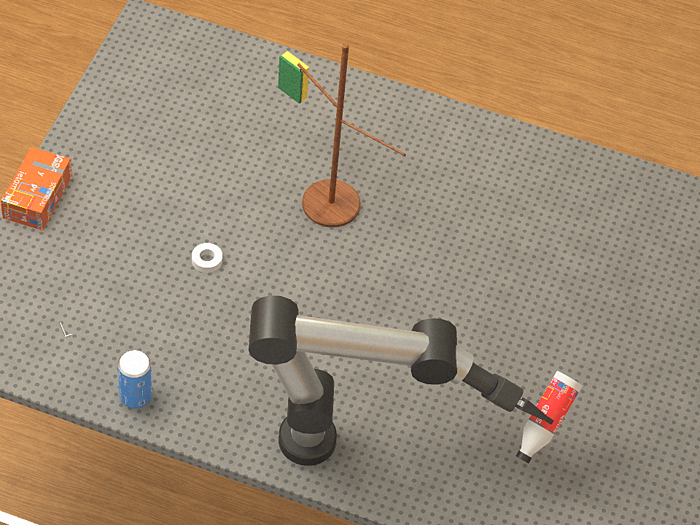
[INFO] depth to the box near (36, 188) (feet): 14.4
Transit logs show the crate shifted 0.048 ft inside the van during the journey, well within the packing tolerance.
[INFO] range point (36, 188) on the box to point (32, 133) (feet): 4.7
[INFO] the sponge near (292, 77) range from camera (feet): 14.1
